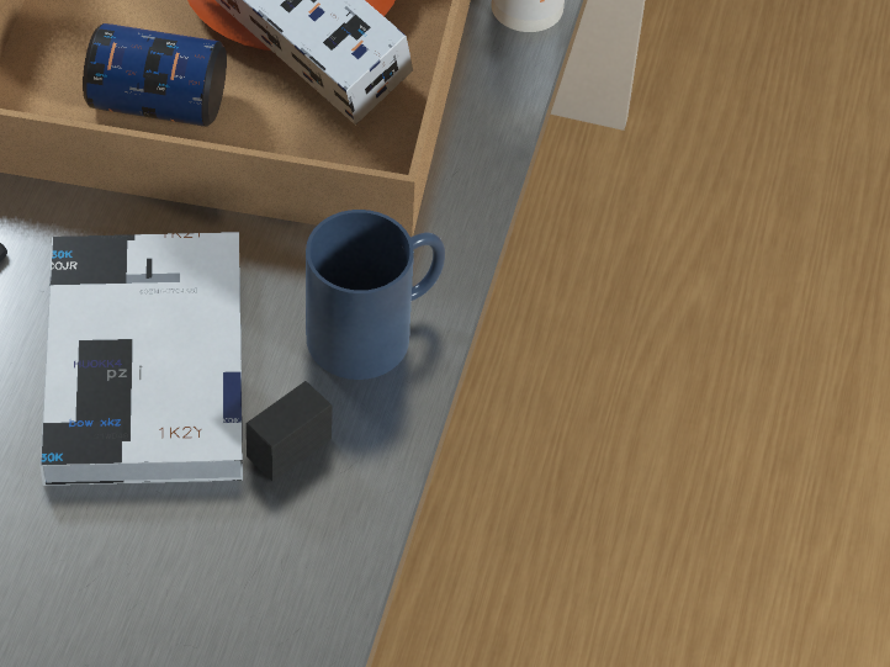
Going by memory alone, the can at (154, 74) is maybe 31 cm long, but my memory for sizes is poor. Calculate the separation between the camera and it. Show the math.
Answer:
True size: about 11.9 cm
Edges: (84, 63), (223, 85)
Apparent size = sqrt((223 - 84)^2 + (85 - 63)^2) = 141 px
Focal length: about 2400 px
Depth = focal length * true size / apparent size = 2400 * 11.9 / 141 = 202.6 cm
